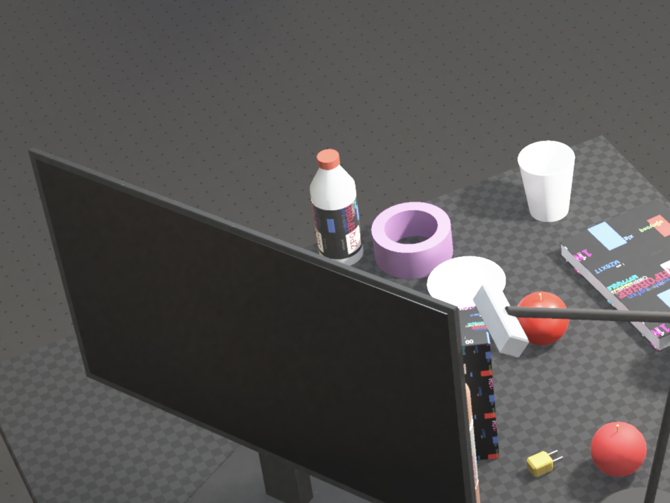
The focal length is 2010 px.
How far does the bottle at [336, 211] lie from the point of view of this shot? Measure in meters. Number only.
2.8

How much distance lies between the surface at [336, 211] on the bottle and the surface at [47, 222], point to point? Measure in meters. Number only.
0.5

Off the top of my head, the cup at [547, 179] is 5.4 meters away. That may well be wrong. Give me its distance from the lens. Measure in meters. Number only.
2.8

